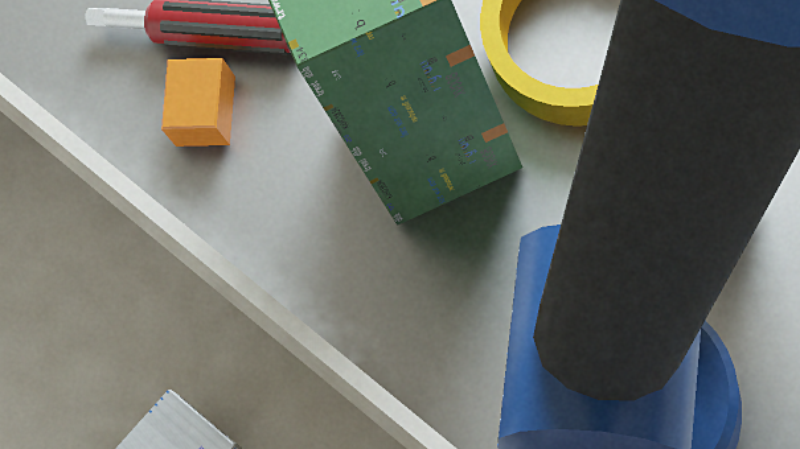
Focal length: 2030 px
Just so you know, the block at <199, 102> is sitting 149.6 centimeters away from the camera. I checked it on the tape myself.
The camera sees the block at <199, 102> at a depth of 149.6 centimeters.
